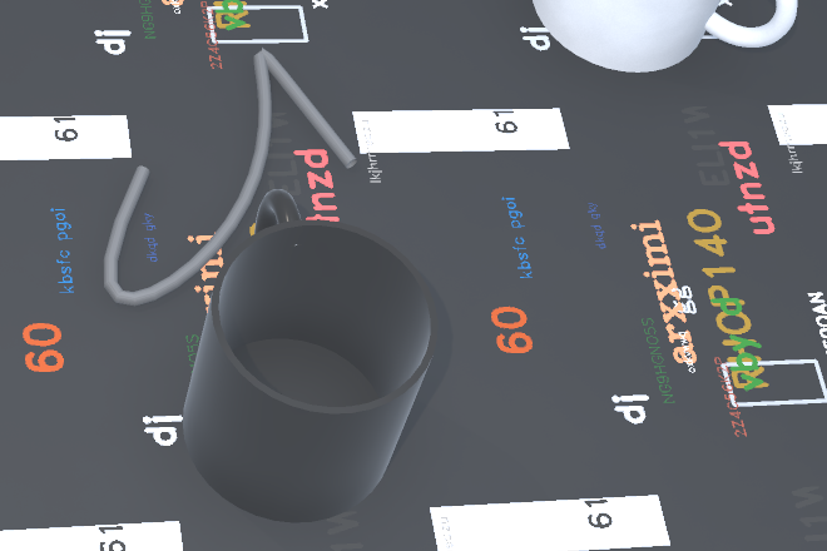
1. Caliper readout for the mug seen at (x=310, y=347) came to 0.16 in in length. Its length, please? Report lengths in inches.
It looks closer to 5.1 in, so I'd double-check that 0.16 in.
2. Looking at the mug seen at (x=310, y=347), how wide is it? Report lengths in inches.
3.5 in
